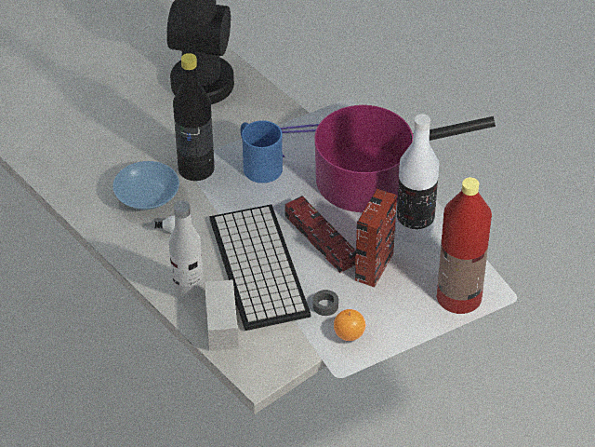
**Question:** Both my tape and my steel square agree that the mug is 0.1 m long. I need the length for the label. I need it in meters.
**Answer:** 0.1 m.

